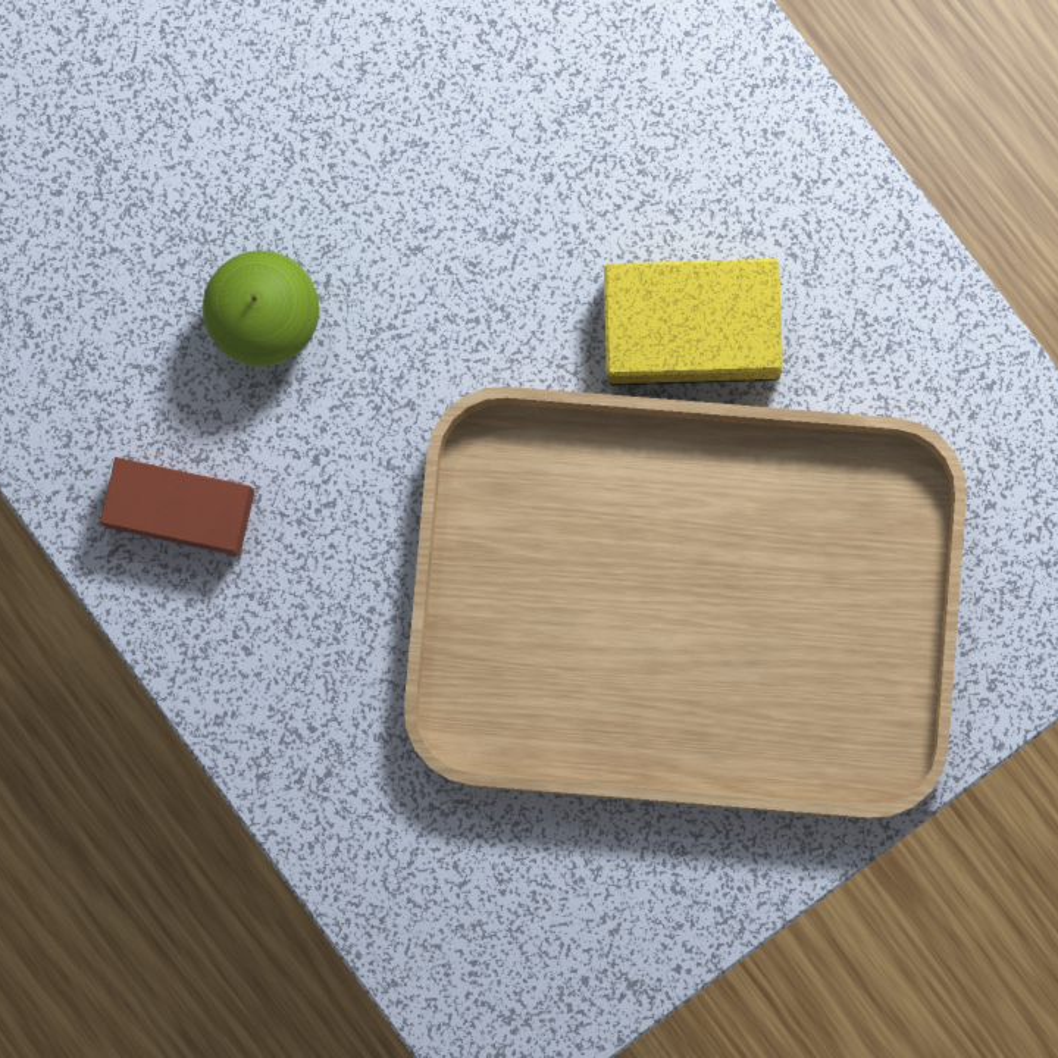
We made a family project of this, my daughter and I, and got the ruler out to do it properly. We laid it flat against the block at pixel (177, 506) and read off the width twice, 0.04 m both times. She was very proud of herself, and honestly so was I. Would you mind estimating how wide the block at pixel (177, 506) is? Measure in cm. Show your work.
Real size: about 4.0 cm (as stated)
There's nothing to calculate: the width is 4.0 cm.
